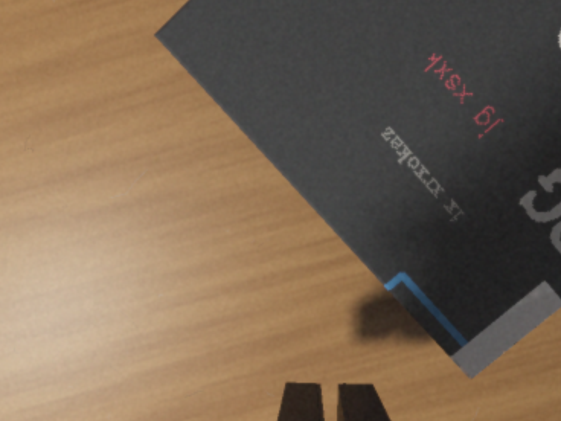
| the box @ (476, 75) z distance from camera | 10 centimeters |
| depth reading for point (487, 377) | 15 centimeters |
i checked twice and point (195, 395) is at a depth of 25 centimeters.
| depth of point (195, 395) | 25 centimeters |
